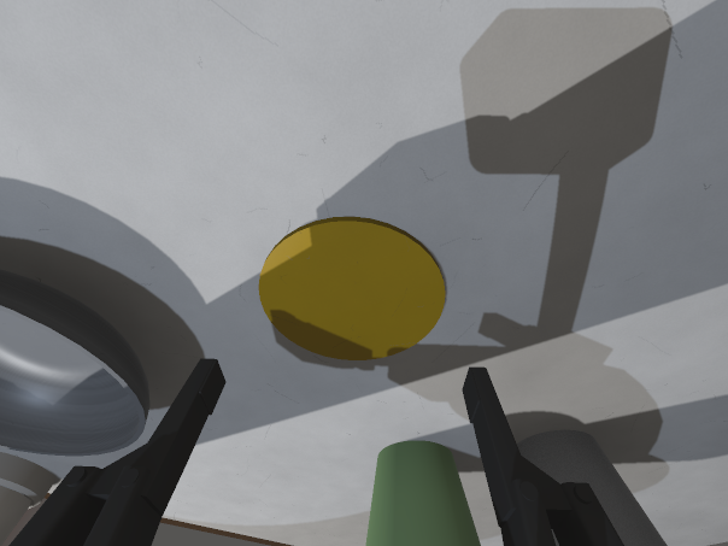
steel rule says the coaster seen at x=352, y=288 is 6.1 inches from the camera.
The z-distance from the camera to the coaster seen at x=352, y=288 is 6.1 inches.
